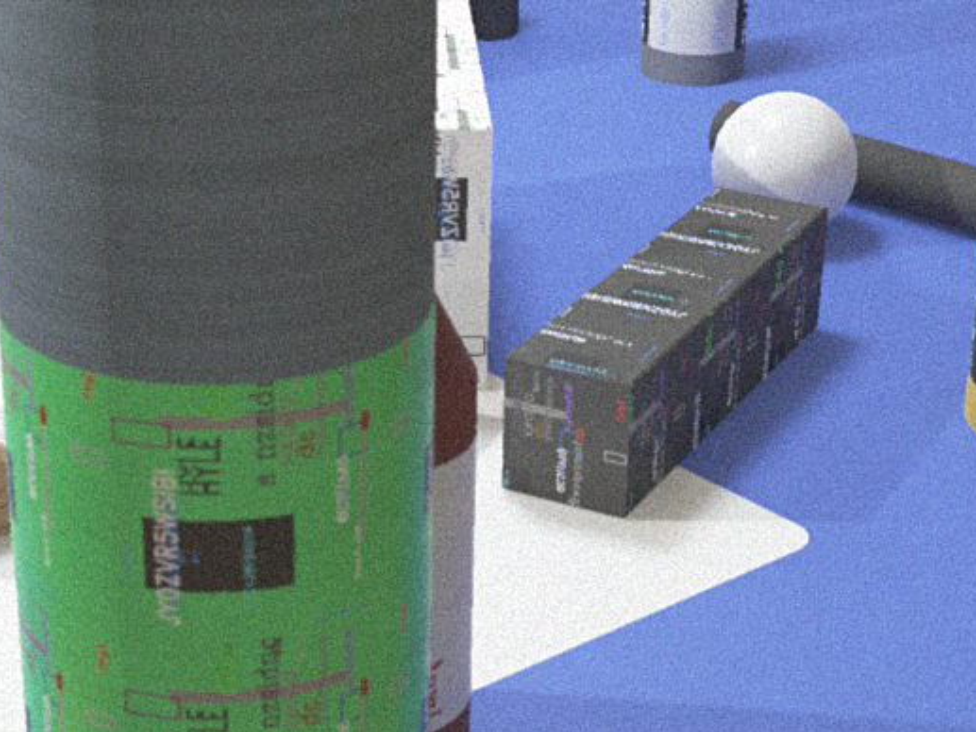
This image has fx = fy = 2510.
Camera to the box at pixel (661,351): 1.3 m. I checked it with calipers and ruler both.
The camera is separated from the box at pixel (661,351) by 1.3 m.
